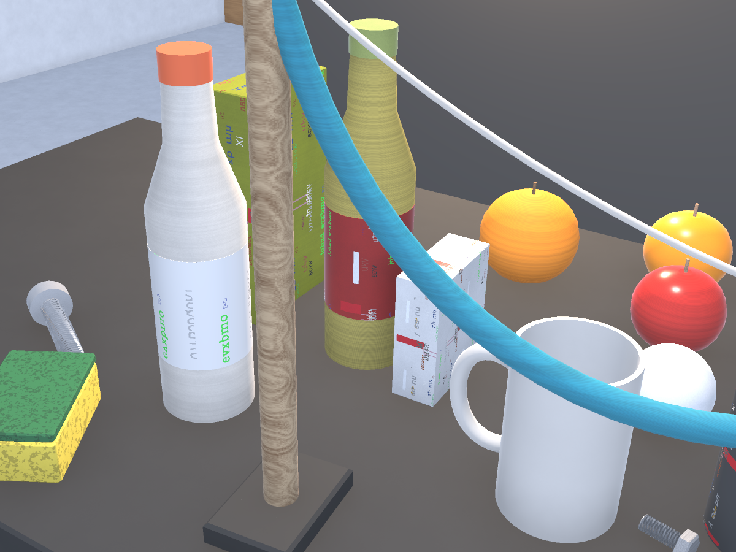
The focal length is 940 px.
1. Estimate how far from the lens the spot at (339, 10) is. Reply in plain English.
About 1.236 m from the camera.
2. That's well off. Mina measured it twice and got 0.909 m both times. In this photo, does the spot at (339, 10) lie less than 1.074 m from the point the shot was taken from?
Yes.
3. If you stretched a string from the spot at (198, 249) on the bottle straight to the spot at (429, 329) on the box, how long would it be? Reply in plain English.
It comes to 0.112 m.
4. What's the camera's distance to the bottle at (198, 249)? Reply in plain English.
0.394 m.
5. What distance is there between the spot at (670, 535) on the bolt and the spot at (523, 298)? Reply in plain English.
0.203 m
